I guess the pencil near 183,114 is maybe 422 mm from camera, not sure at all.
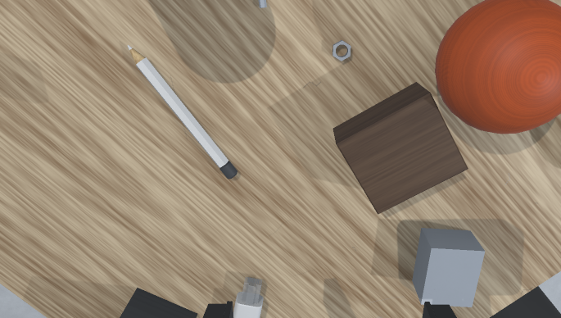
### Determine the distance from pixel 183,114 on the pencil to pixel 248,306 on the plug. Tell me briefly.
Roughly 134 mm in a straight line.

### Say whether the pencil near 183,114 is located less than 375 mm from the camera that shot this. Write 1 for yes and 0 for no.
1

